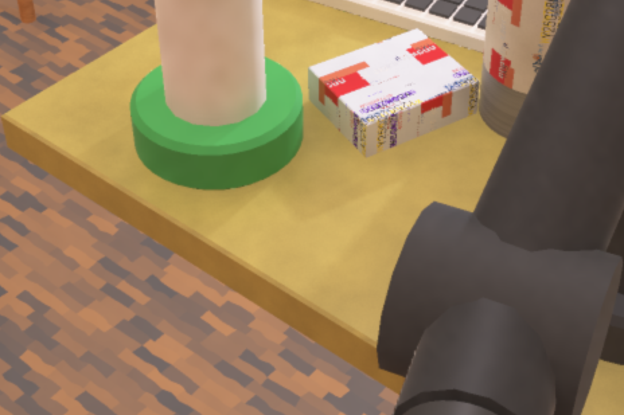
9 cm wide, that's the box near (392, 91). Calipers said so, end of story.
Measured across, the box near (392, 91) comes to 9 cm.
